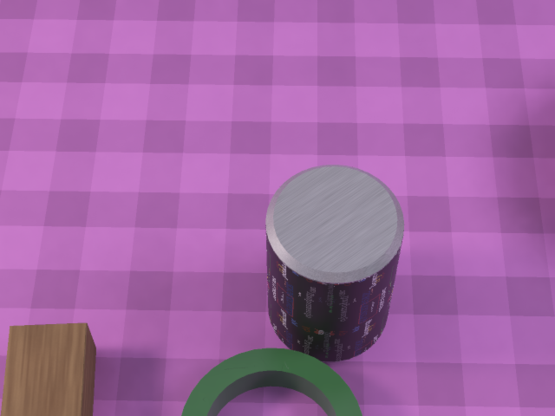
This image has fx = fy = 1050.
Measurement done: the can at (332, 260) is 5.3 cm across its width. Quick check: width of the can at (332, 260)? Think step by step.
Actual span = 5.3 cm (from the question)
No estimate is needed, so the answer is 5.3 cm.
